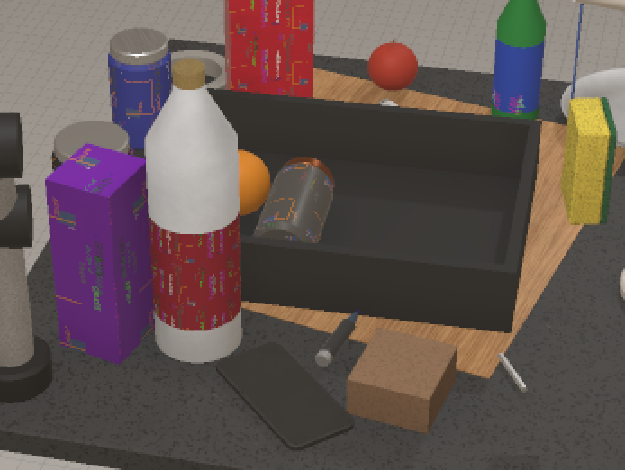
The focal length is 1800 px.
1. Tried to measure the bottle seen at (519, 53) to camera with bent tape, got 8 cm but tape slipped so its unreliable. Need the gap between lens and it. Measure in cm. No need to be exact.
Approx. 212 cm.
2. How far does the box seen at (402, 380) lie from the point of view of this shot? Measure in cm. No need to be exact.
Approx. 170 cm.
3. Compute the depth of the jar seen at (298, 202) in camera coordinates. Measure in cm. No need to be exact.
Approx. 190 cm.
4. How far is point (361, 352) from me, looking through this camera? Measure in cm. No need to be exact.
Approx. 181 cm.
